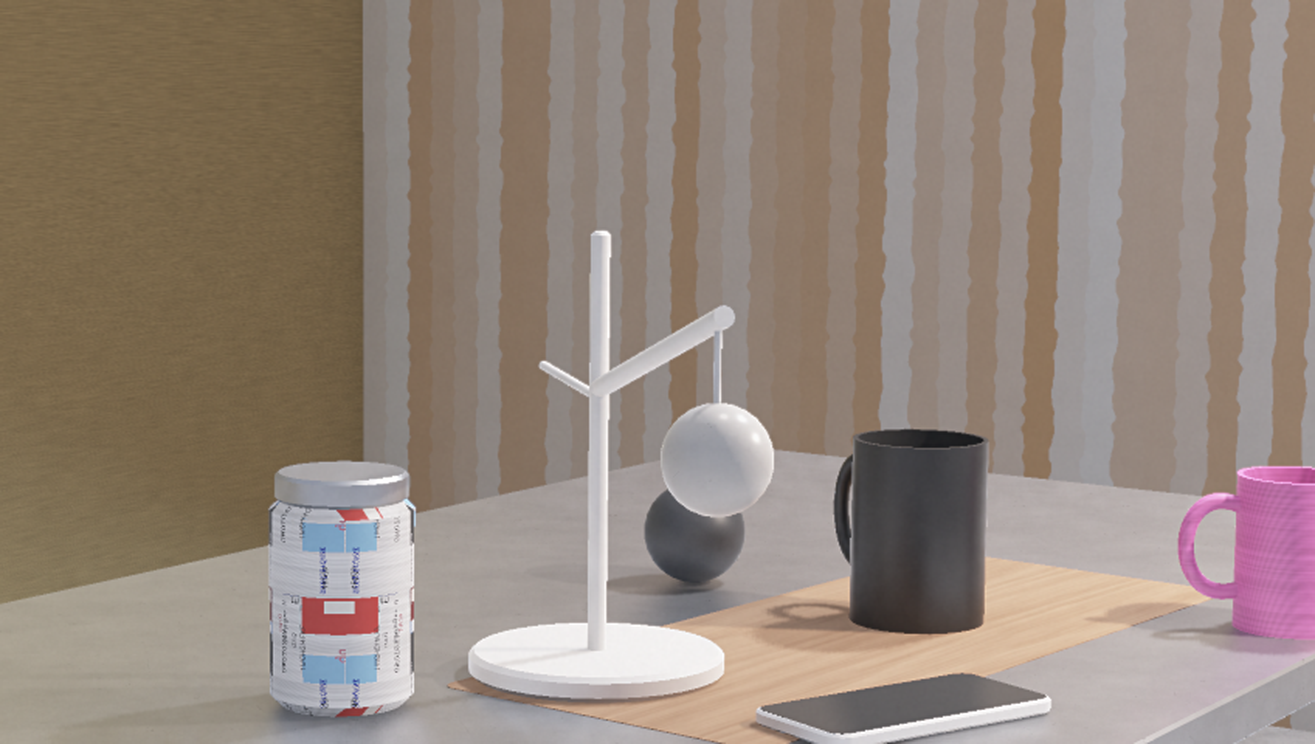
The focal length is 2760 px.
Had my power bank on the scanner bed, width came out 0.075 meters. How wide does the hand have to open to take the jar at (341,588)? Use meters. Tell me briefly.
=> The width of the jar at (341,588) is 0.07 meters.
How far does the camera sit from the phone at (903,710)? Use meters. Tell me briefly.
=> The phone at (903,710) is at a depth of 1.44 meters.
